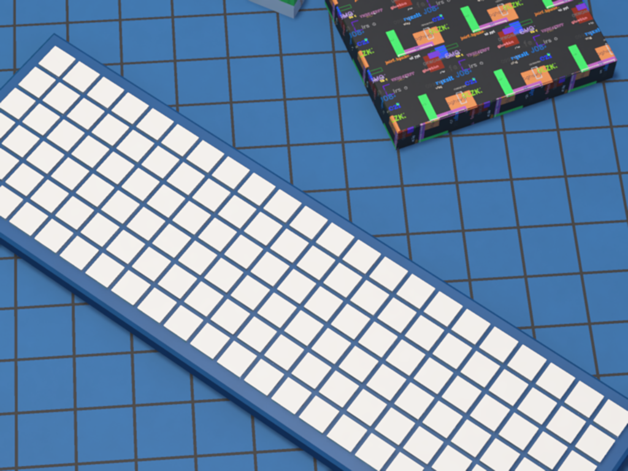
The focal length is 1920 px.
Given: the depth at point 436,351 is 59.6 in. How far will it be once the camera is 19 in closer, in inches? 40.6 in
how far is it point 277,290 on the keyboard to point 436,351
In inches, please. 5.4 in
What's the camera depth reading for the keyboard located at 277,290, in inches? 60.6 in
